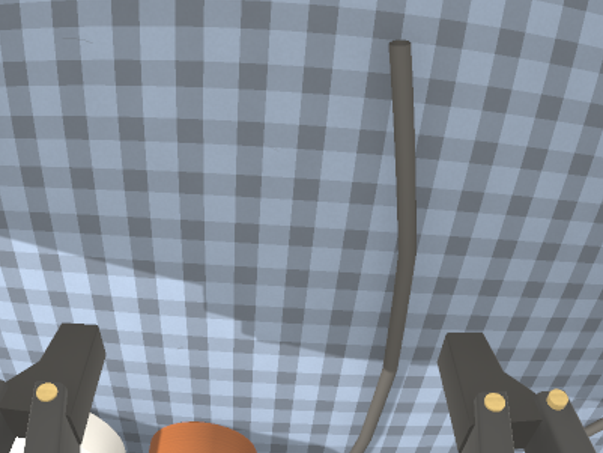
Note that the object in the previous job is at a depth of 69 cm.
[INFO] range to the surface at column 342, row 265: 14.6 cm.
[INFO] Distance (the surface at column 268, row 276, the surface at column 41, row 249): 6.2 cm.
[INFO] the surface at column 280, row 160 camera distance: 12.9 cm.
